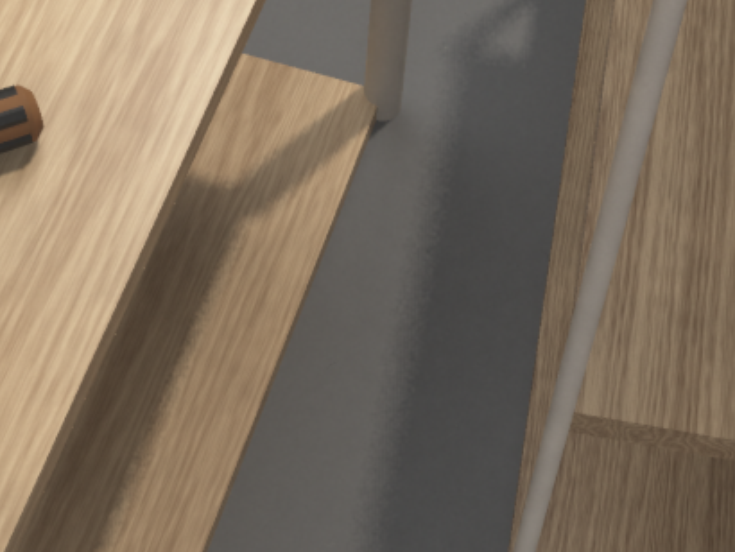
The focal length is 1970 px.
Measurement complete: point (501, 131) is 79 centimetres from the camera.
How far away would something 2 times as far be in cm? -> 158 centimetres
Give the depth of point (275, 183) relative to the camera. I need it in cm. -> 75.9 centimetres
